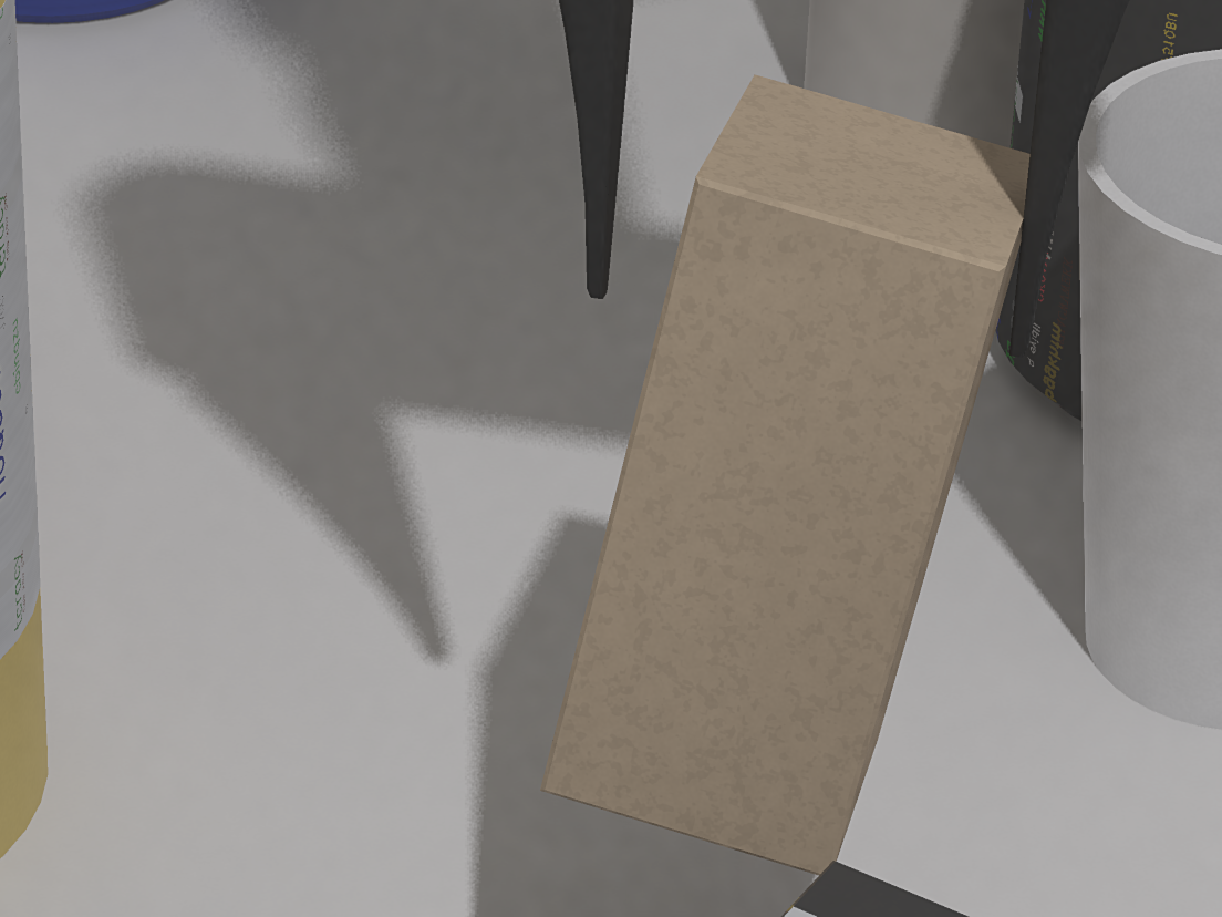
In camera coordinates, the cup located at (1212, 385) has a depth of 29.9 inches.
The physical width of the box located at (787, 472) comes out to 1.9 inches.
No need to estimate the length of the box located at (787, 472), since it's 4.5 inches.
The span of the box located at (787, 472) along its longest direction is 4.5 inches.
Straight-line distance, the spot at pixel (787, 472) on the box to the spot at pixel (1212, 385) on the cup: 4.4 inches.
